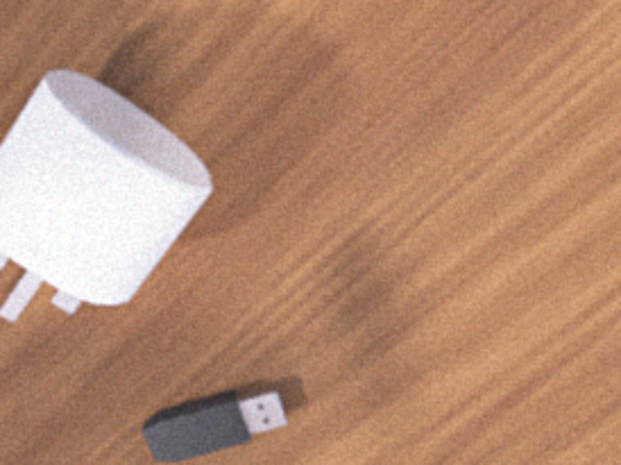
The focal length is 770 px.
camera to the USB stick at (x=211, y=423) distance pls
Approximately 22.4 cm.
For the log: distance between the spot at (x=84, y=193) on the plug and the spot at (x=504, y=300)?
Approximately 12.5 cm.
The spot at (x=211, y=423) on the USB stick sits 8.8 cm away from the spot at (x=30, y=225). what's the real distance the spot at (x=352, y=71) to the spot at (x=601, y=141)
Approximately 7 cm.
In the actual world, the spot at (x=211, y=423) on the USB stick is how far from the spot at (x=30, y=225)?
8.8 cm.
